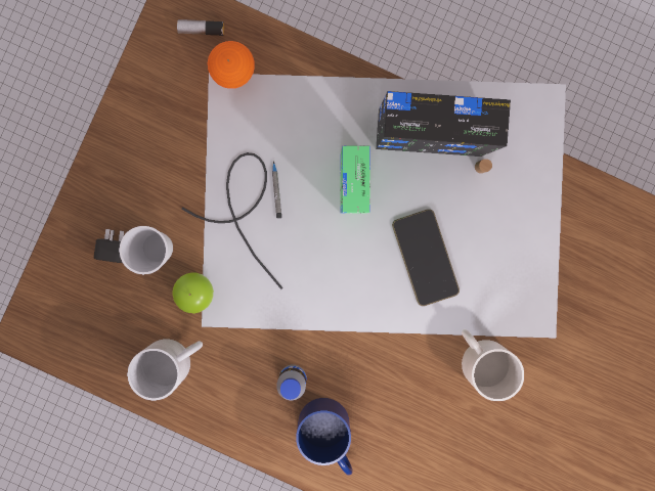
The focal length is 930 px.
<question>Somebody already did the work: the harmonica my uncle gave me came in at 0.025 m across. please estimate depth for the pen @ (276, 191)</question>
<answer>about 1.44 m</answer>
